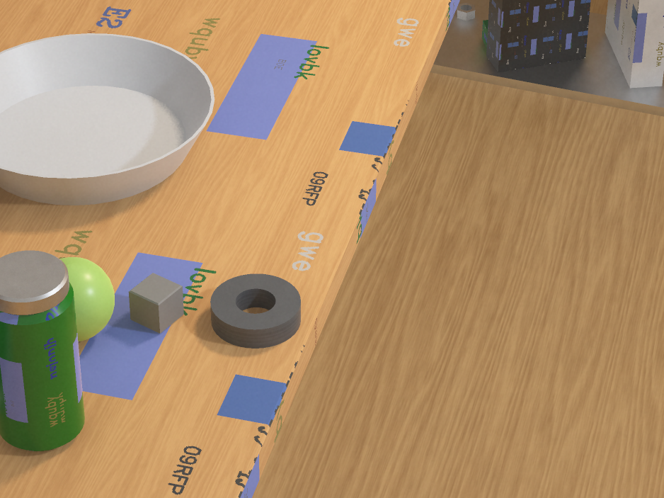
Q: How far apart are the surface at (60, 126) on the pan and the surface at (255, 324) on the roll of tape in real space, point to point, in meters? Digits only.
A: 0.36
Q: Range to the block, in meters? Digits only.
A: 1.57
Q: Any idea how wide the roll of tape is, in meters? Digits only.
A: 0.07
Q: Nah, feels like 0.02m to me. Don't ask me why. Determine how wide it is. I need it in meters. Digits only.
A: 0.07
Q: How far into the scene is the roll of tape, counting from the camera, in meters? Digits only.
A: 1.56
